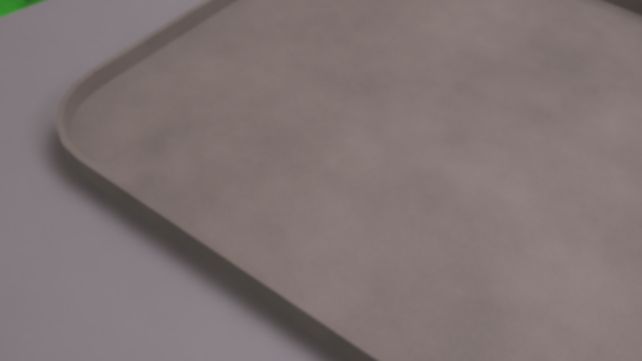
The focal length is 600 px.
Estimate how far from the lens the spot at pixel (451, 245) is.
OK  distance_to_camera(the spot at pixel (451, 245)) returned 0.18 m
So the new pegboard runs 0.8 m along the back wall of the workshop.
0.18 m
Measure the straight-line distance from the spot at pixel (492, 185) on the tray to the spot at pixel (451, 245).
Around 0.03 m
